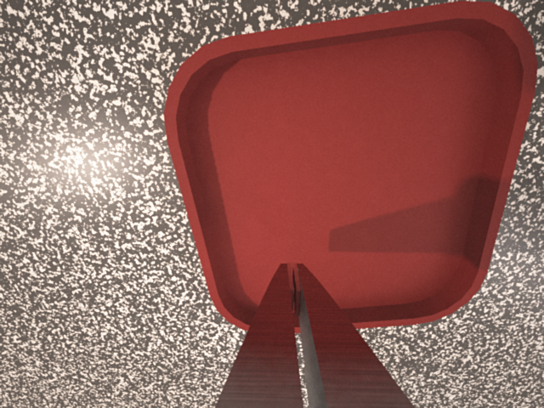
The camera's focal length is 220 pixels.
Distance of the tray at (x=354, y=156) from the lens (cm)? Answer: About 12.7 centimetres.
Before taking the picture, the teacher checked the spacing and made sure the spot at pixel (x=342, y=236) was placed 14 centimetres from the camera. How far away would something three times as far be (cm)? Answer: 42 centimetres.
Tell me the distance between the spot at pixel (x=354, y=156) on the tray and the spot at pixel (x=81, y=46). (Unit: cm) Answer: About 15.1 centimetres.
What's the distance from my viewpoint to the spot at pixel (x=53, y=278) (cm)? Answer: About 15.9 centimetres.
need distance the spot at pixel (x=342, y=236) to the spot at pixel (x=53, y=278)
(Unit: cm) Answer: About 20.7 centimetres.
